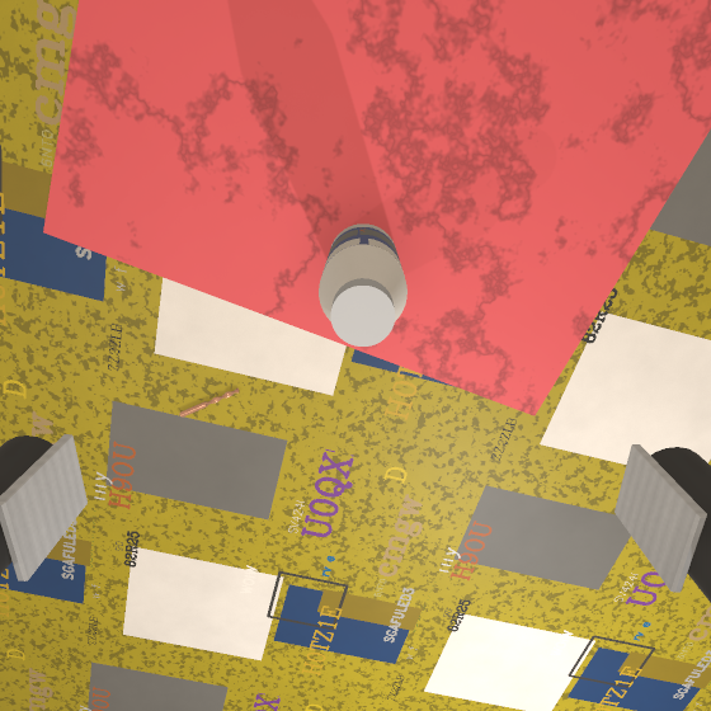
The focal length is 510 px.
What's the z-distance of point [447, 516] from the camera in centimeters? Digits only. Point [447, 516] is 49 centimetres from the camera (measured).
49

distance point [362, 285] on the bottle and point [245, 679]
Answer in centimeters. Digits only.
54.3

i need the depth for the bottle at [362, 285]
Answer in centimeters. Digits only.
25.5

